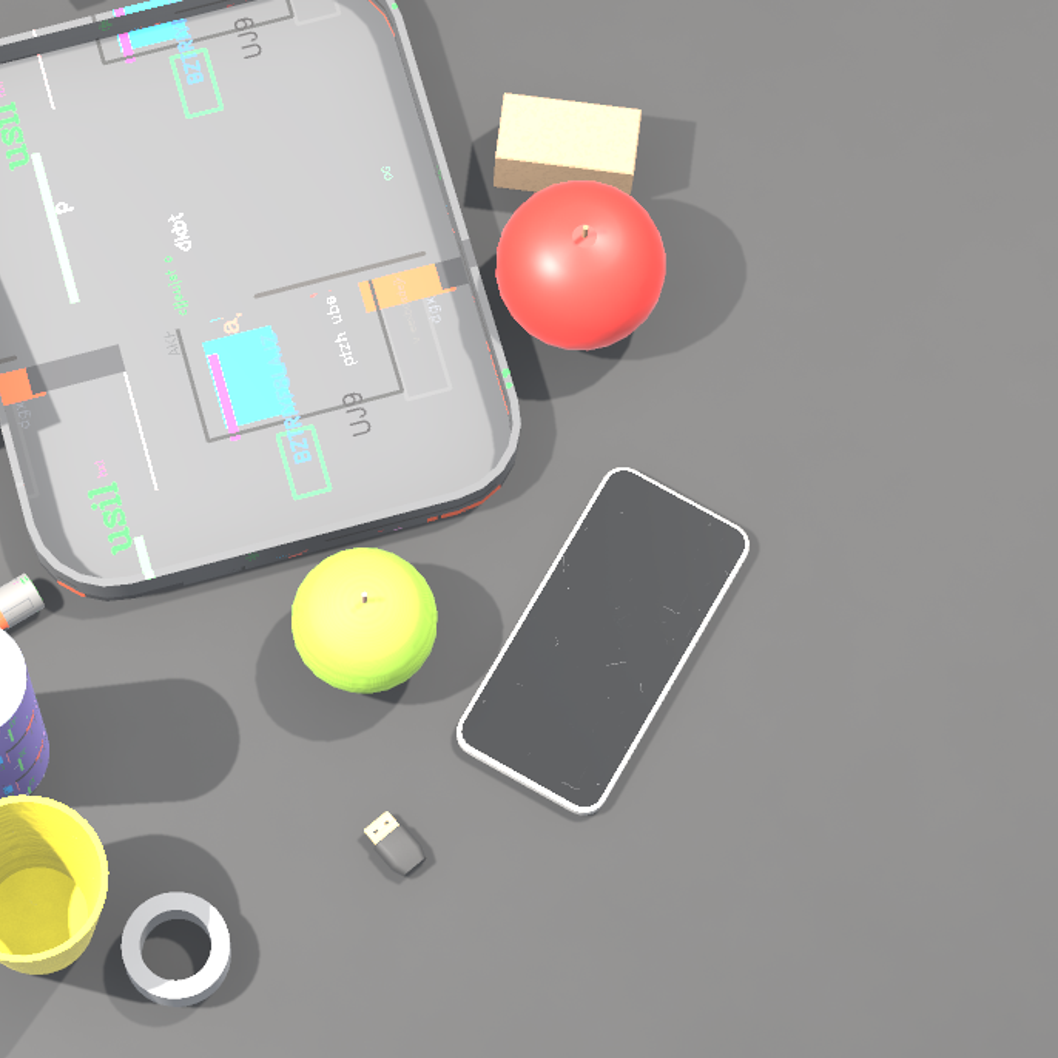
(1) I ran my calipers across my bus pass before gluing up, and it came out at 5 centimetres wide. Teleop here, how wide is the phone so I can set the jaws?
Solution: The width of the phone is 7 centimetres.
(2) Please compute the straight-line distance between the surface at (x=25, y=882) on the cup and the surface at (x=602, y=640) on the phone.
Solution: The direct distance between the surface at (x=25, y=882) on the cup and the surface at (x=602, y=640) on the phone works out to 28 centimetres.
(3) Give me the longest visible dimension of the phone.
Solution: The true length of the phone, not its pixel size, is 15 centimetres.
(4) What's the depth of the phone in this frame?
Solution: The scene depth at the phone is 181 centimetres.
